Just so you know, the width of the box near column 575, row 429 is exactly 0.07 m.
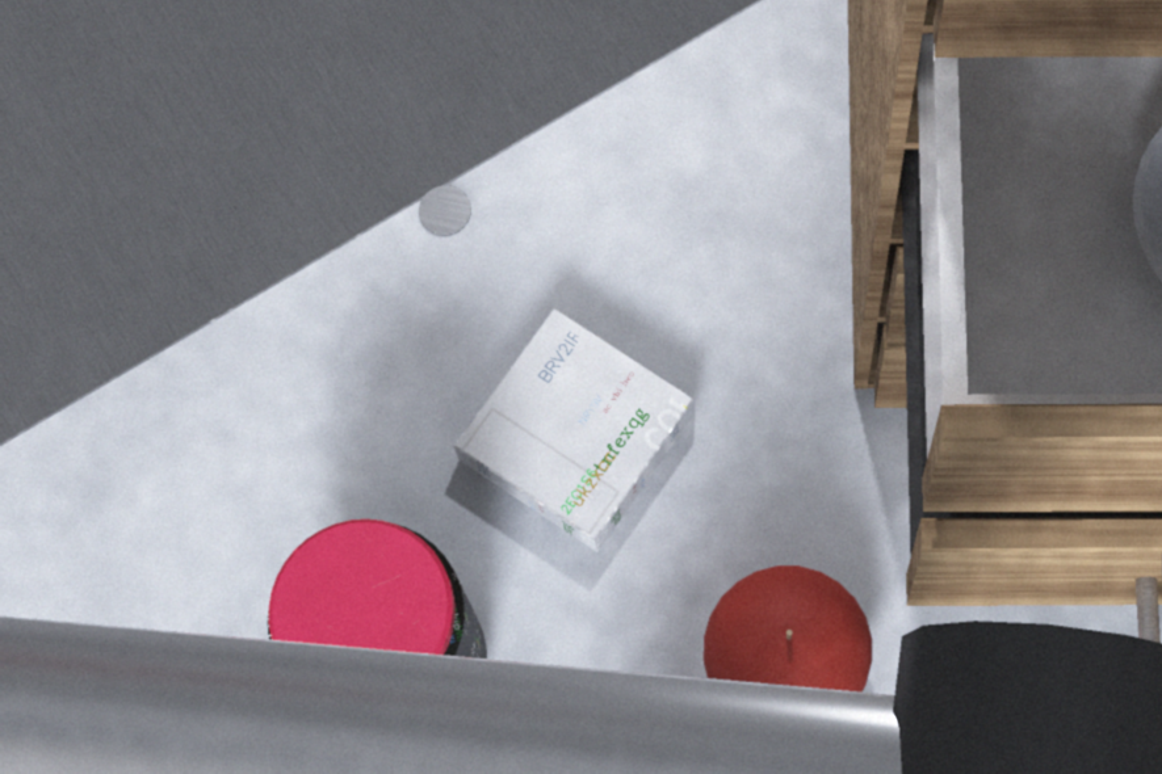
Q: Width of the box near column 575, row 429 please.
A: The width across the box near column 575, row 429 works out to 0.07 m.
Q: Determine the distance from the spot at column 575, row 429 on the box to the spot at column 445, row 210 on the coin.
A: A string stretched from the spot at column 575, row 429 on the box to the spot at column 445, row 210 on the coin would measure 0.12 m.
